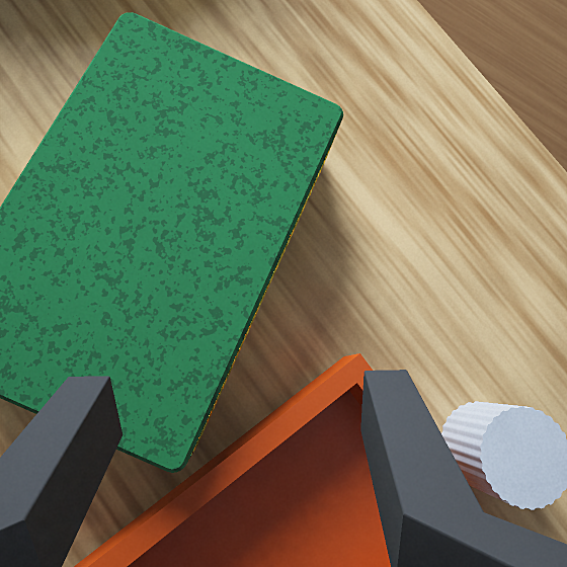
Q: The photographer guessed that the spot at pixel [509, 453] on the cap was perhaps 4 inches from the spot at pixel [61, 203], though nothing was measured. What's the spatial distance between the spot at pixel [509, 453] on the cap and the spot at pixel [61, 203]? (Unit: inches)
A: 5.5
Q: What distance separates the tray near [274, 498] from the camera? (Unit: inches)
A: 5.4
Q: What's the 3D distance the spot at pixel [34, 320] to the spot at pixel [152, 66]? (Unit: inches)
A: 3.1
